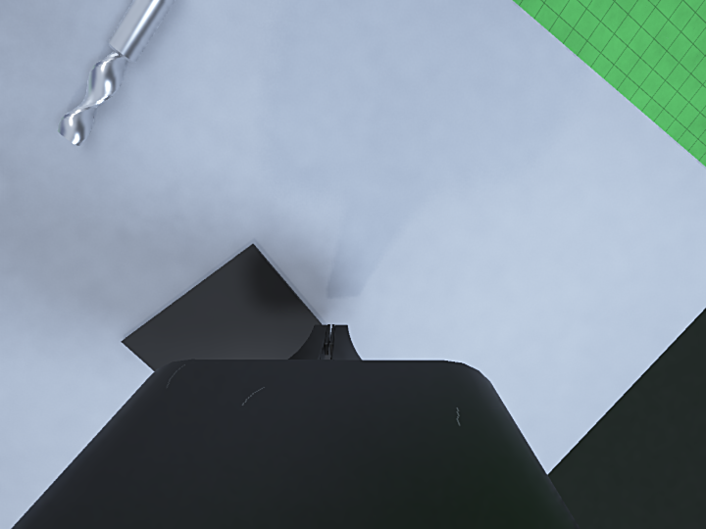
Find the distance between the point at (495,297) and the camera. Roughly 0.184 m from the viewpoint.
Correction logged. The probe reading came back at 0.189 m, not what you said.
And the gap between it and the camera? Depth: 0.189 m.
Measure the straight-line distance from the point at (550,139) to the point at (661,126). Straight line: 0.992 m.
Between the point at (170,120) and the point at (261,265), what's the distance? 0.079 m
